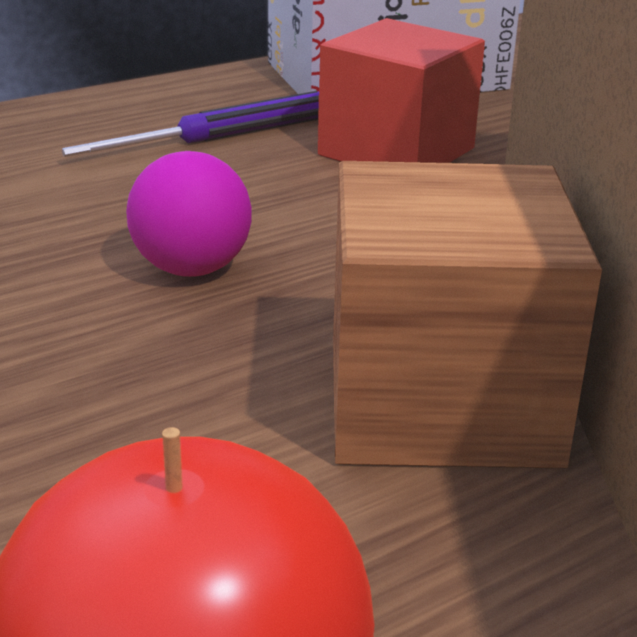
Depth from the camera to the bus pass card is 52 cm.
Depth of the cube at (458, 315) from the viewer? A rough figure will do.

around 24 cm

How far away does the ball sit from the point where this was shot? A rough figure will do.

around 32 cm

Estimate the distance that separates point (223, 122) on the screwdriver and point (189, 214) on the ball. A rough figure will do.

around 13 cm

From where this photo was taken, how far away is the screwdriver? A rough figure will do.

around 43 cm

